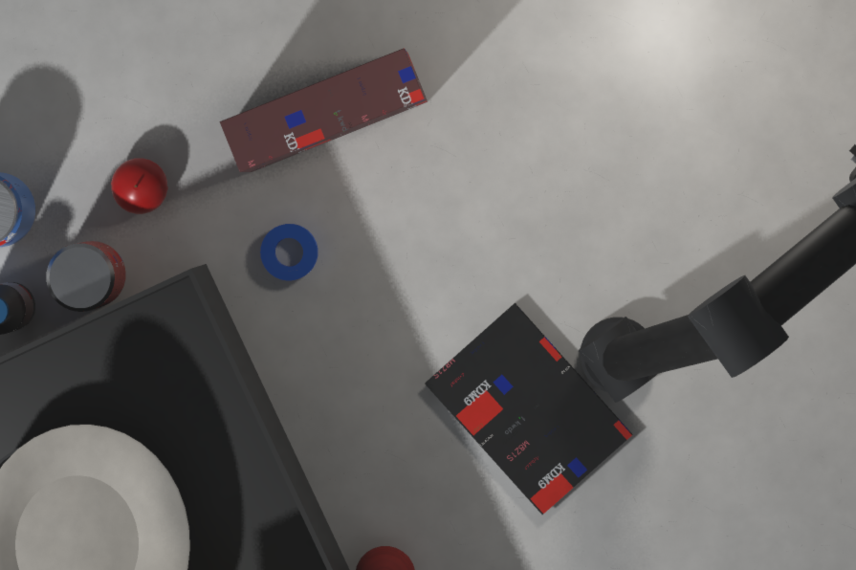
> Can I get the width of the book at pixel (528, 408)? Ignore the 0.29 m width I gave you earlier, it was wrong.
Around 0.13 m.
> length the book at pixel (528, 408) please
Around 0.2 m.
